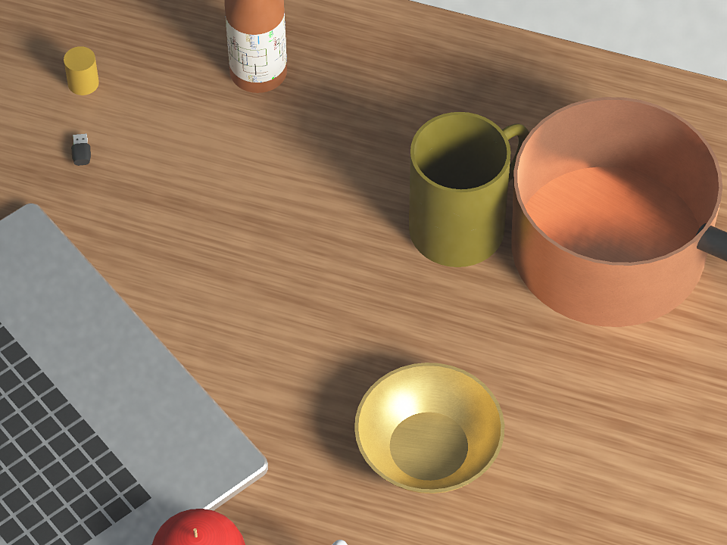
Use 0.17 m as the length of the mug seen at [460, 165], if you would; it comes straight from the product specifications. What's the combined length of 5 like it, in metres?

It works out to 0.85 m.

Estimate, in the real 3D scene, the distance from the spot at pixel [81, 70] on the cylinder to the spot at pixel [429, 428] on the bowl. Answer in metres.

From the spot at pixel [81, 70] on the cylinder to the spot at pixel [429, 428] on the bowl it is 0.59 m.

